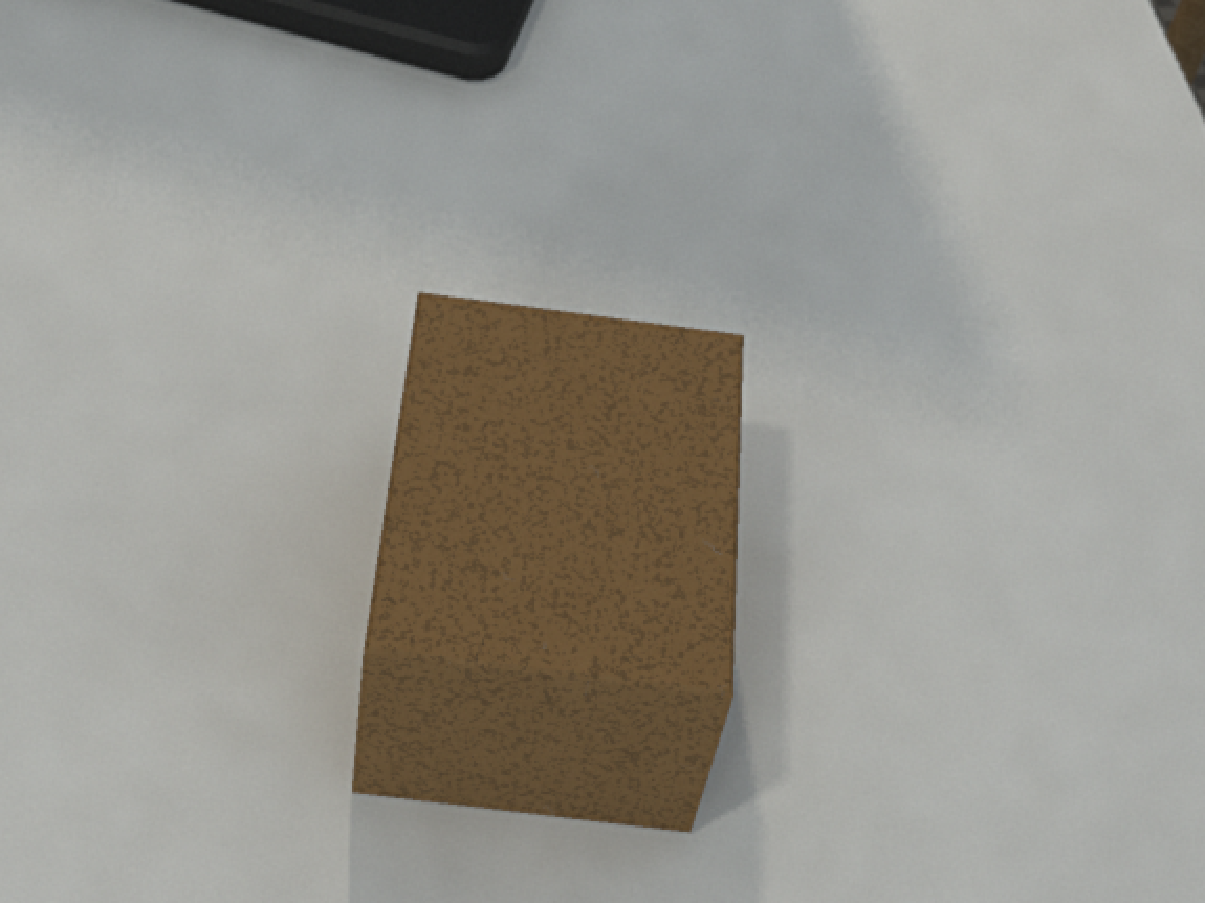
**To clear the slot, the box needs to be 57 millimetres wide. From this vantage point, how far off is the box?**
416 millimetres

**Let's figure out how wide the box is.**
64 millimetres

